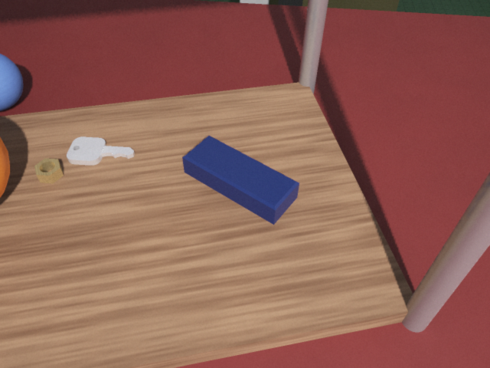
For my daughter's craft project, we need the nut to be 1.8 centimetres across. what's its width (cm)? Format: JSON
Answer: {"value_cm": 1.3}
